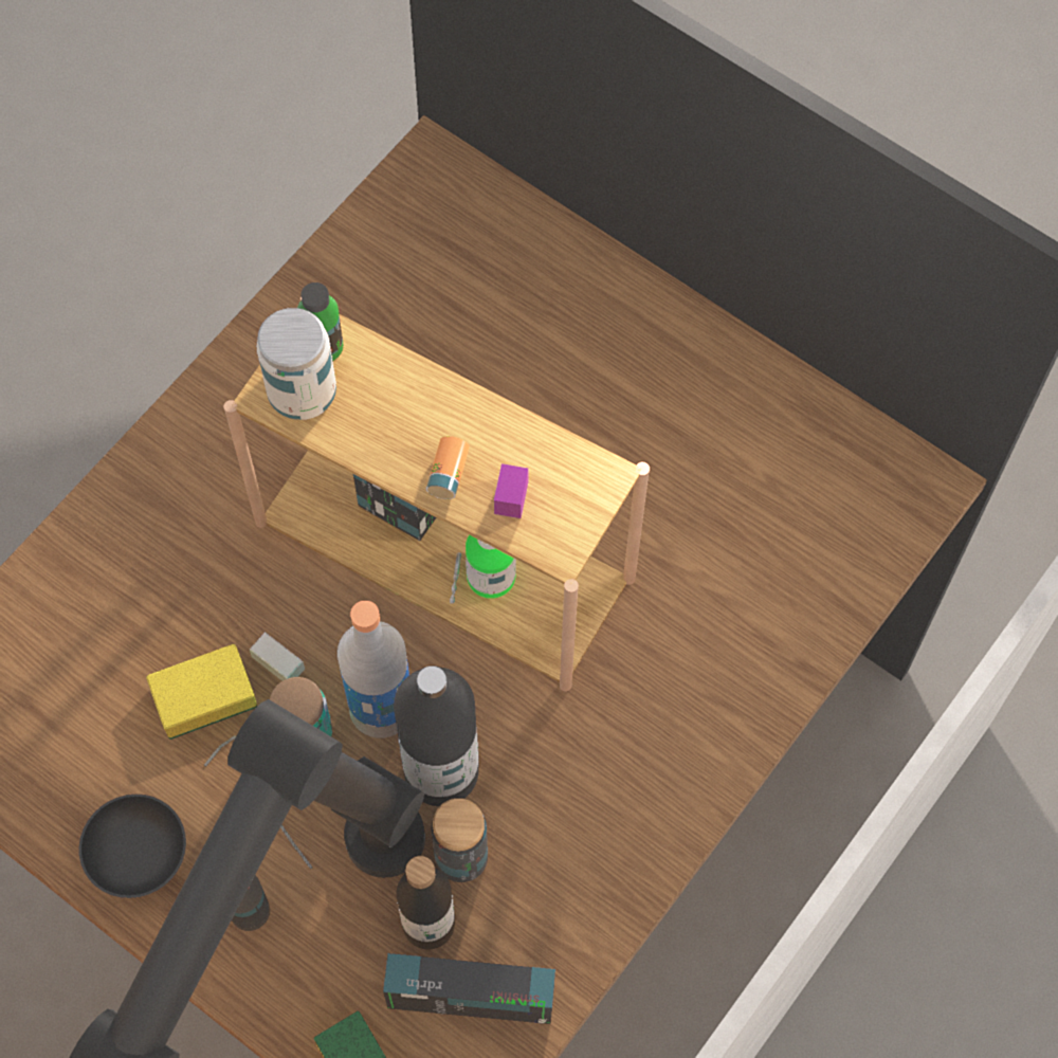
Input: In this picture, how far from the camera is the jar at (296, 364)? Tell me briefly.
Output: I'd estimate 7.4 feet.
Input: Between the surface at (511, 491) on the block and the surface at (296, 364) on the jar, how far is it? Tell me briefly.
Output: That's roughly 0.9 feet.
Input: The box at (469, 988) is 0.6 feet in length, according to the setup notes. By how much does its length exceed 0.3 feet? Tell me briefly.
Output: Going by the figure you gave, it's 0.3 feet.
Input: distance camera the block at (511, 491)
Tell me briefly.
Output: Depth: 7.5 feet.
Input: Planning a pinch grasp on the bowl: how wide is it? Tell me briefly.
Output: 0.4 feet
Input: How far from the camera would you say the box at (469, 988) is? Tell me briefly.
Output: It's 7.6 feet away.
